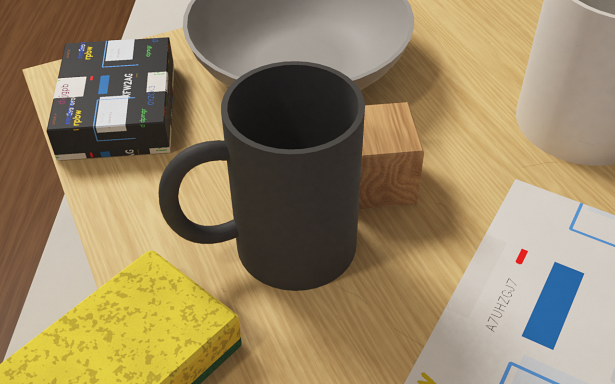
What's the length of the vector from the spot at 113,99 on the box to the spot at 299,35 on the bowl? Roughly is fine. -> 16 centimeters
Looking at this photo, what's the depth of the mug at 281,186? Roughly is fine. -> 35 centimeters
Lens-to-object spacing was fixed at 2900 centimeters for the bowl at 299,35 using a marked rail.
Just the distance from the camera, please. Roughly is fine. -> About 57 centimeters, going by the photo. Is 2900 centimeters a typo?
